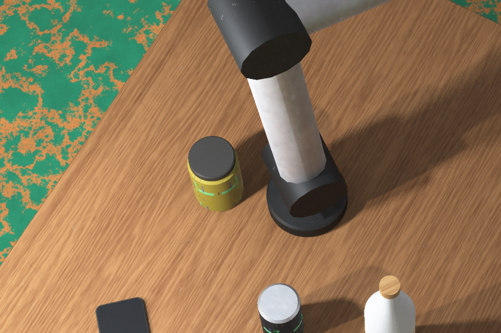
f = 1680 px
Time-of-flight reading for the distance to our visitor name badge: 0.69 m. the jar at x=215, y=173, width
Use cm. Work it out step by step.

Distance from the camera: about 266.5 cm
Edges: (191, 178), (239, 168)
Size in pixels = sqrt((239 - 191)^2 + (178 - 168)^2) = 49 px
Physical size = distance from the camera * size in pixels / focal length = 266.5 * 49 / 1680 = 7.8 cm
